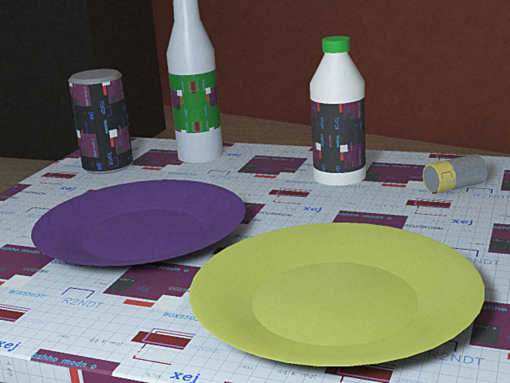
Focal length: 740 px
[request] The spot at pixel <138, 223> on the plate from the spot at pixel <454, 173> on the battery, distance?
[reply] Going straight from the spot at pixel <138, 223> on the plate to the spot at pixel <454, 173> on the battery covers 0.341 m.
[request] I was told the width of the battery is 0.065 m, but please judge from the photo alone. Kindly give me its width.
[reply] The battery measures 0.031 m across.
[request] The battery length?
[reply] The longest visible dimension of the battery is 0.069 m.
